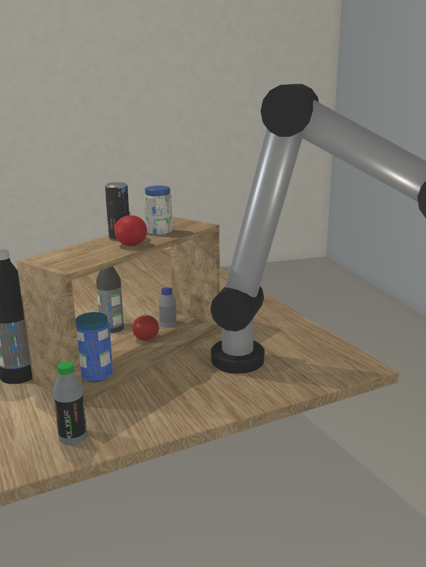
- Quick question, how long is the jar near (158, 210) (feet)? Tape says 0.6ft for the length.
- 0.6ft
